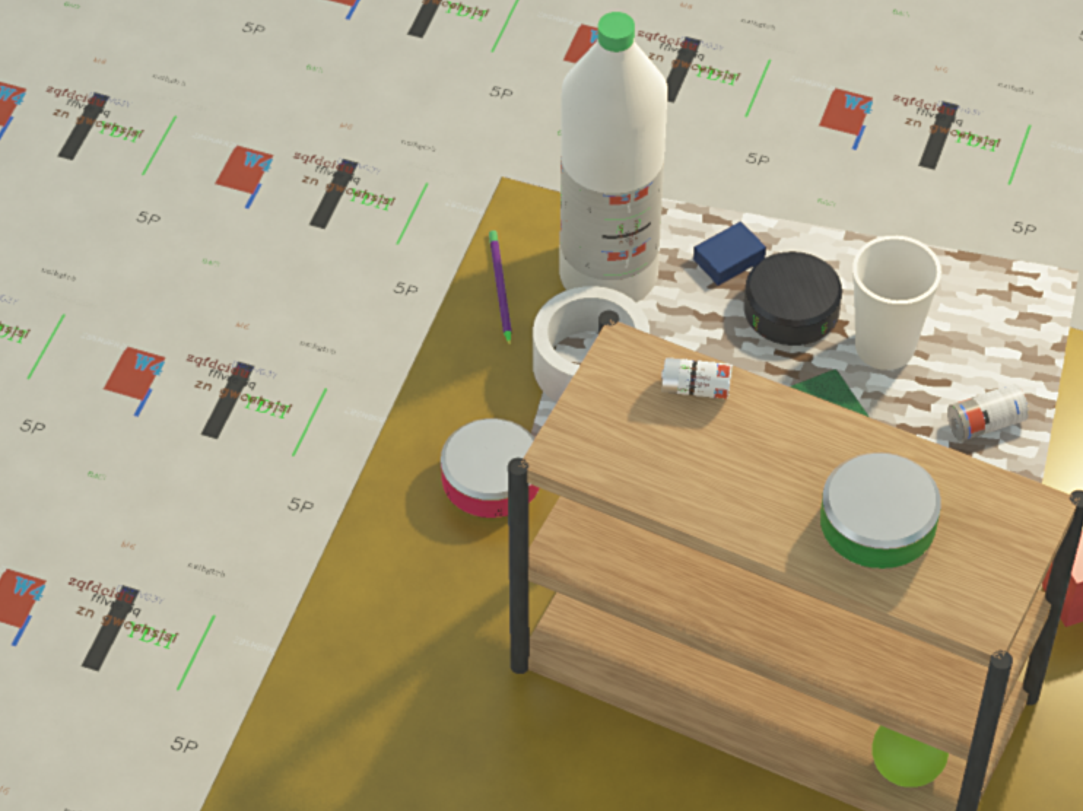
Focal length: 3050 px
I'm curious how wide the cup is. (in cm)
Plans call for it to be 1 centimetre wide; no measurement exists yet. 7 centimetres.
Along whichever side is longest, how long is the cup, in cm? 11 centimetres.
